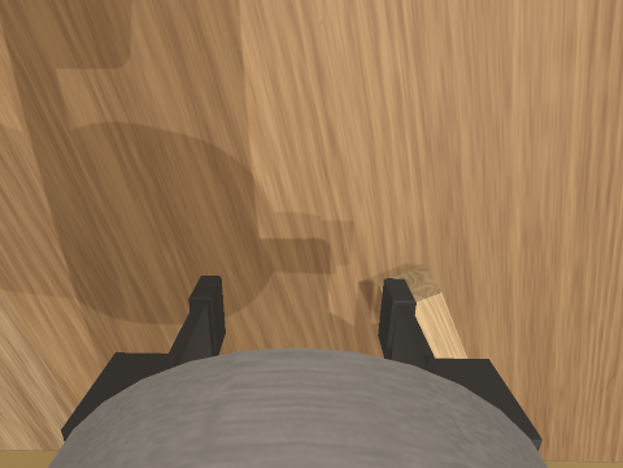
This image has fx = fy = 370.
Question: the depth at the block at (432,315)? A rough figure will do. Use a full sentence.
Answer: The block at (432,315) has a depth from the camera of 15 centimetres.

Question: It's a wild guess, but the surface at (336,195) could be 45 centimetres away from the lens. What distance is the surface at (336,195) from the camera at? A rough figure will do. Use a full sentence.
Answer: The depth of the surface at (336,195) is 16 centimetres.

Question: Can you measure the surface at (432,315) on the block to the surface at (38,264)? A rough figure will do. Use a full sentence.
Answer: The surface at (432,315) on the block and the surface at (38,264) are 18 centimetres apart.

